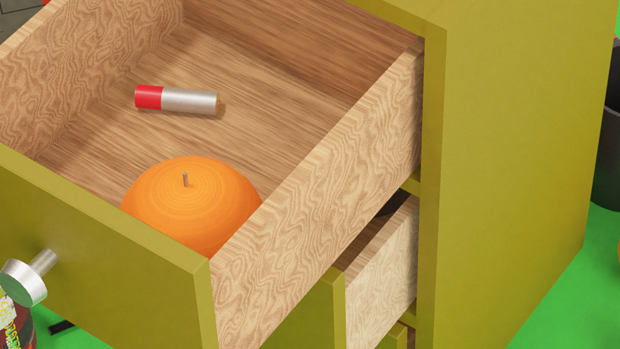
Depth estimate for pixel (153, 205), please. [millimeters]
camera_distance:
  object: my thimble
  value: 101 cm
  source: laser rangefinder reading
905 millimeters
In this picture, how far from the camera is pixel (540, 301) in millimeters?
1292 millimeters
